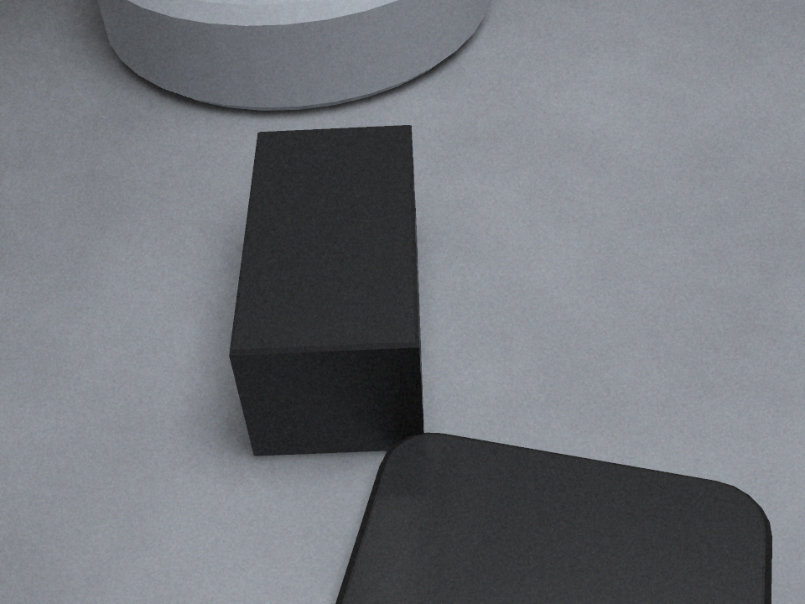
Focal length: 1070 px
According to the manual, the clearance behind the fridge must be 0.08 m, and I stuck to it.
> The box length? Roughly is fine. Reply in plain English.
About 0.08 m.
